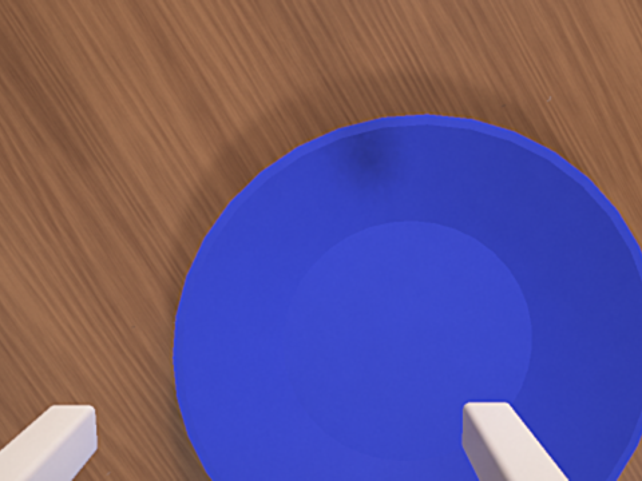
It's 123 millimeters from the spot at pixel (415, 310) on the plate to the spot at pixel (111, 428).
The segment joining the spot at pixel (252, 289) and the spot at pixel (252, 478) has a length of 66 millimeters.
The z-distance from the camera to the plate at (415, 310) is 207 millimeters.
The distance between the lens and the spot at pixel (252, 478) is 200 millimeters.
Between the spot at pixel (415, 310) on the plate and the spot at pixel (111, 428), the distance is 123 millimeters.
